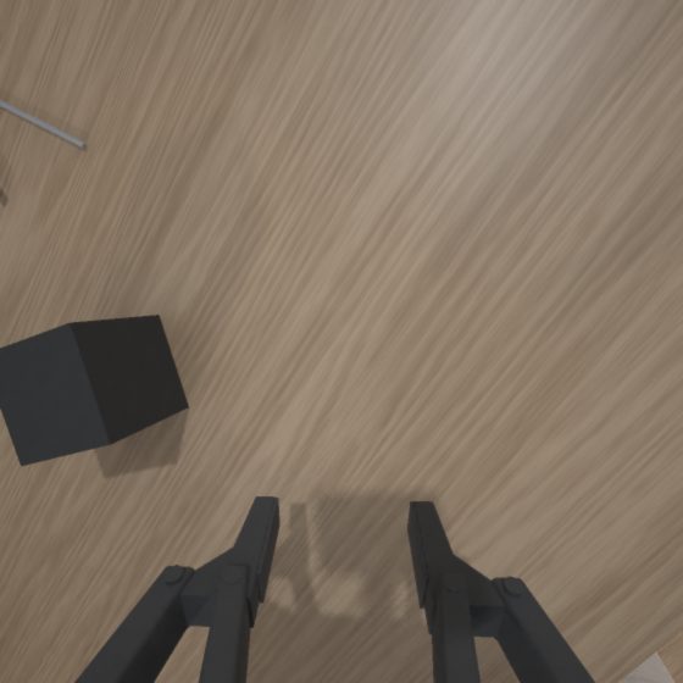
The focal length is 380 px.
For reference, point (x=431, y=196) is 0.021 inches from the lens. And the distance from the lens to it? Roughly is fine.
0.021 inches can't be right. It looks like about 6 inches.
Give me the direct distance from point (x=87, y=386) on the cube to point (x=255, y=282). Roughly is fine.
3 inches.
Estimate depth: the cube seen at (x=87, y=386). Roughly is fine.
5 inches.
